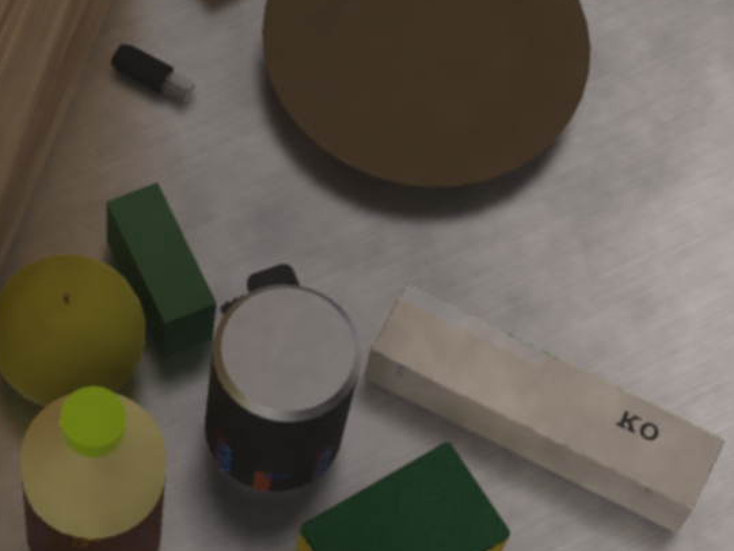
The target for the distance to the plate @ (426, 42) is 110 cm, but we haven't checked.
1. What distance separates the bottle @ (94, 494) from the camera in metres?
1.134 meters
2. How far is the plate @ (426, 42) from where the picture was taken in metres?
1.41 meters
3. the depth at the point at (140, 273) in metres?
1.285 meters
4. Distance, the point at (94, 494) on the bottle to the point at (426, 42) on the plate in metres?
0.398 meters
